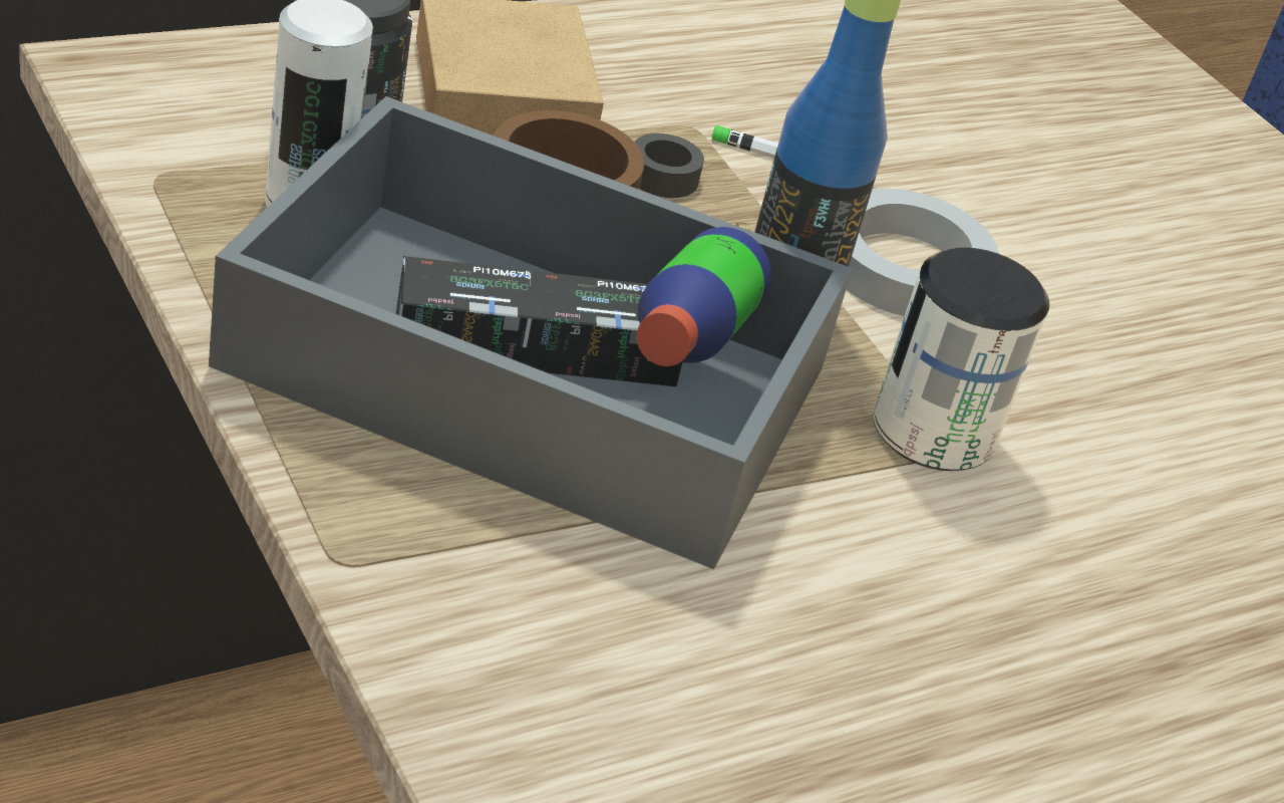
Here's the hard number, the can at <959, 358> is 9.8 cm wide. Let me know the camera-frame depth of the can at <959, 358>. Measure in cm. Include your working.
Real size = 9.8 cm (from the question)
Edge pixels: (896, 338), (1021, 380)
Size in the image = sqrt((1021 - 896)^2 + (380 - 338)^2) = 132 px
Focal length: about 2010 px
Distance = focal length * real size / size in the image = 2010 * 9.8 / 132 = 149.2 cm
